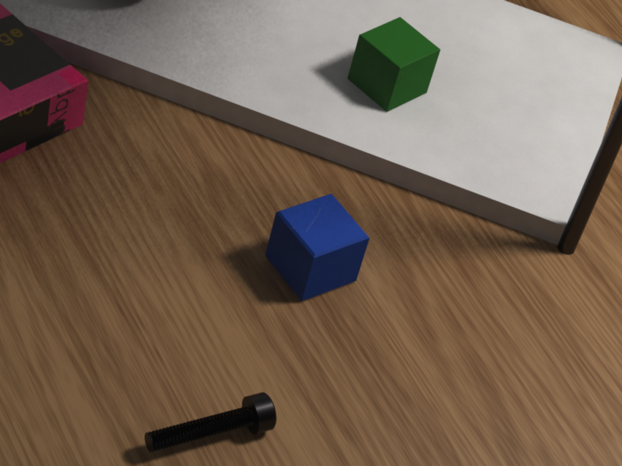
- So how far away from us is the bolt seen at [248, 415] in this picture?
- ~0.636 m
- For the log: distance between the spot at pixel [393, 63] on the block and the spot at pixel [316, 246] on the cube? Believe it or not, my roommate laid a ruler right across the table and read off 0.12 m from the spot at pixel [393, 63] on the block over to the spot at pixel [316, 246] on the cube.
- 0.12 m
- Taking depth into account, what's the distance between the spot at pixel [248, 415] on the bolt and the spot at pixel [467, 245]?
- ~0.156 m
